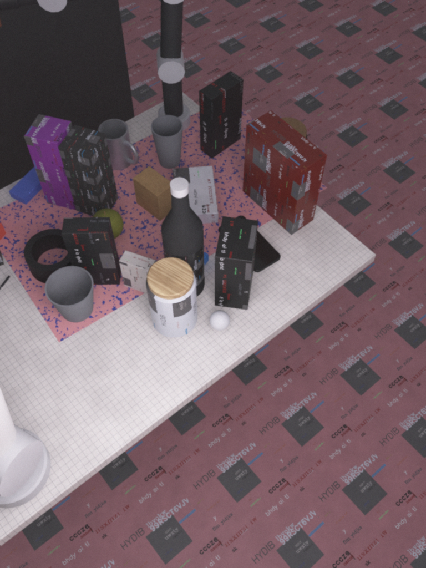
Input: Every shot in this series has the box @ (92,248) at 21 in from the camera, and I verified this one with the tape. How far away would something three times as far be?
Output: That comes to 63 in.
